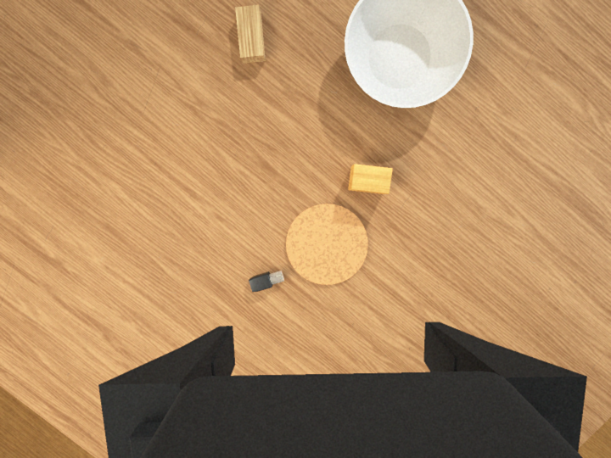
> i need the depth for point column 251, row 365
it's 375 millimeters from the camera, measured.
375 millimeters.
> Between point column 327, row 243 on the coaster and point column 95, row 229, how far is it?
About 259 millimeters.
